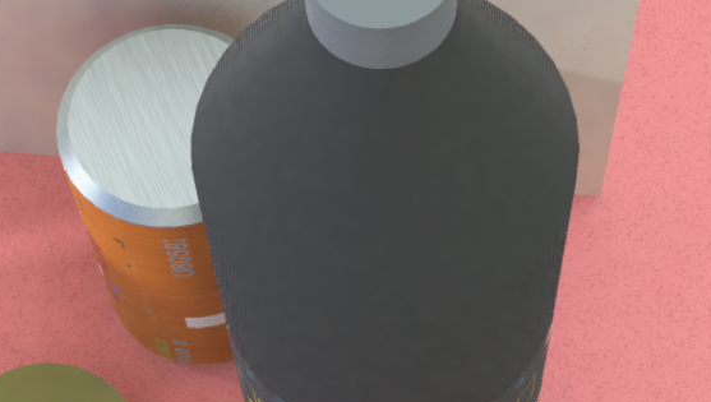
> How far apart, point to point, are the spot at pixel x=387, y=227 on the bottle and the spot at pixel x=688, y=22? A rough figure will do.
34 centimetres
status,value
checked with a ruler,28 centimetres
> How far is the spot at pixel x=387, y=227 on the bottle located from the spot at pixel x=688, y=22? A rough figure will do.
28 centimetres
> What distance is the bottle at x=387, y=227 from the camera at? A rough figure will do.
35 centimetres
